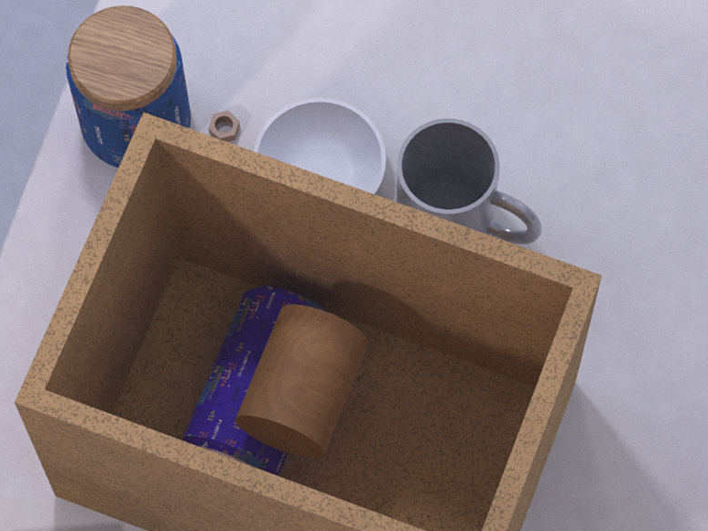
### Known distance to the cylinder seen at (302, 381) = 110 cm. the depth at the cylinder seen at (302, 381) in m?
1.1

